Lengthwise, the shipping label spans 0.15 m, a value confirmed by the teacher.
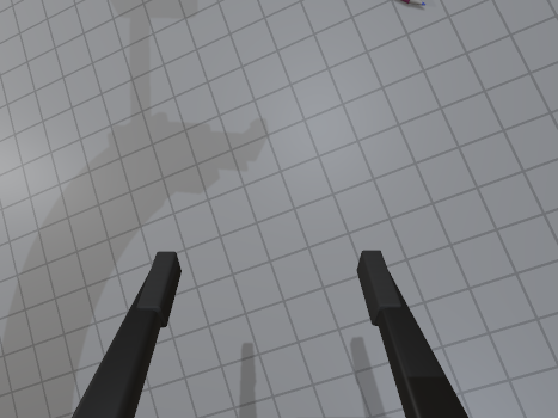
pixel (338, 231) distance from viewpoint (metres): 0.26
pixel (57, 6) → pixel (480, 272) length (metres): 0.48
